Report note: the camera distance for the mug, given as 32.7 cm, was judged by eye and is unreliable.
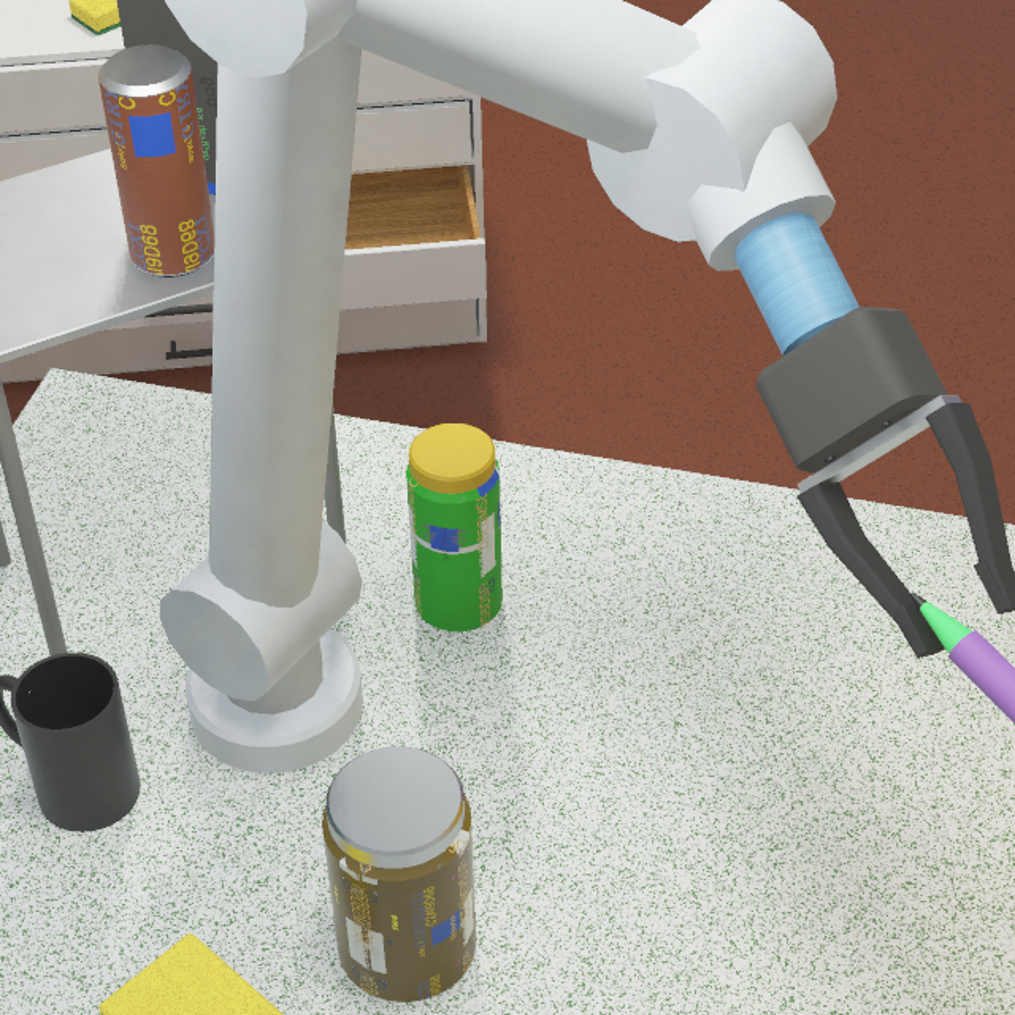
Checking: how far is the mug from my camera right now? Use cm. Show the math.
Real span: about 11.5 cm
Edge pixels: (41, 661), (105, 827)
Apparent span = sqrt((105 - 41)^2 + (827 - 661)^2) = 178 px
Focal length: about 2000 px
Depth = focal length * real span / apparent span = 2000 * 11.5 / 178 = 129.2 cm
